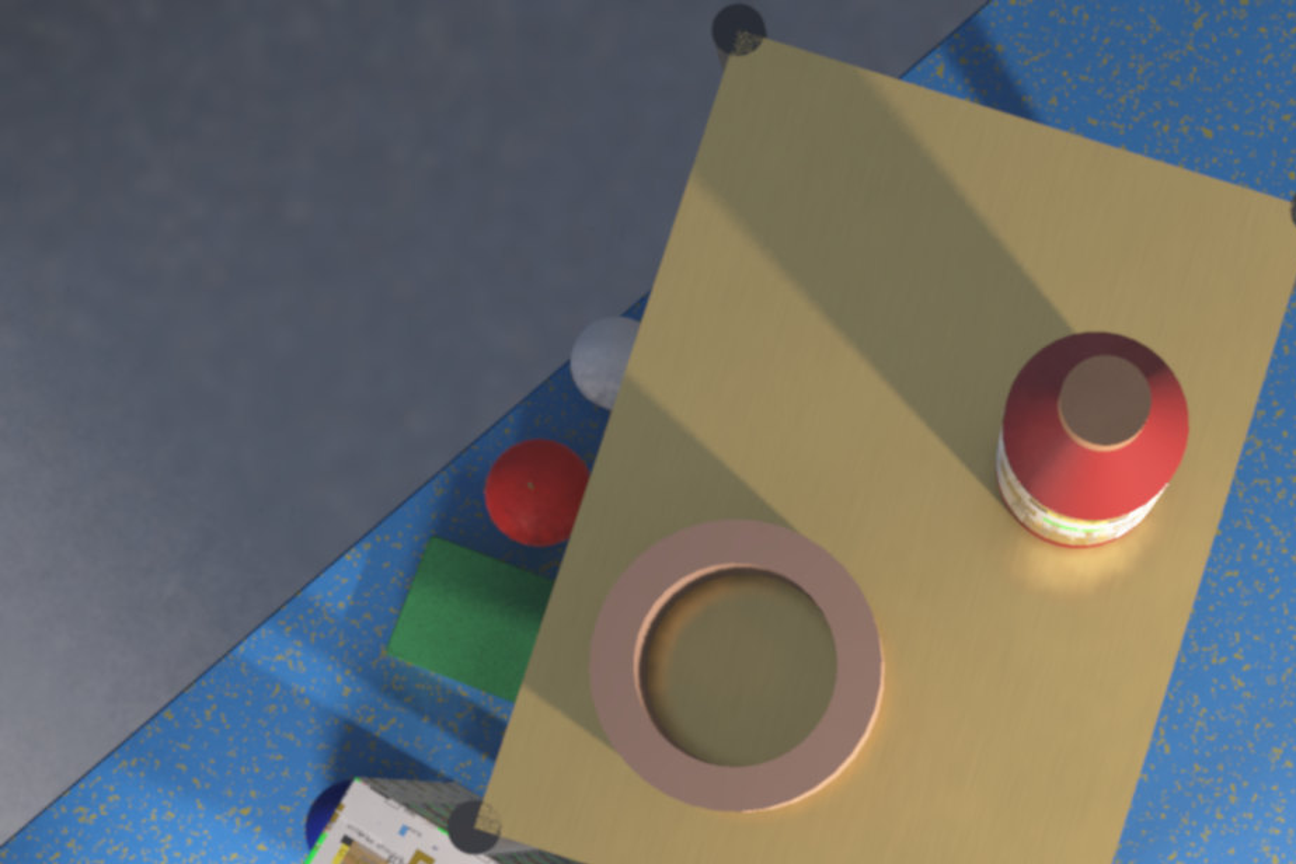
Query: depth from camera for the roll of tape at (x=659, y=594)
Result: I'd estimate 1027 millimeters.
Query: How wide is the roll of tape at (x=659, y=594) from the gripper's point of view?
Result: Around 108 millimeters across.
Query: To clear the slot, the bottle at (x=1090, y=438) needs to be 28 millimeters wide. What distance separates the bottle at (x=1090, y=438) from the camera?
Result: 902 millimeters from the camera.
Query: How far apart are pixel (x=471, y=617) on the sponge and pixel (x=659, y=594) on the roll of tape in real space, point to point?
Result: roughly 574 millimeters
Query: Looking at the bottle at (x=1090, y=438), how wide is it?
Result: 63 millimeters
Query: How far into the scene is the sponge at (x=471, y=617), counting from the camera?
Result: It's roughly 1579 millimeters from the lens.
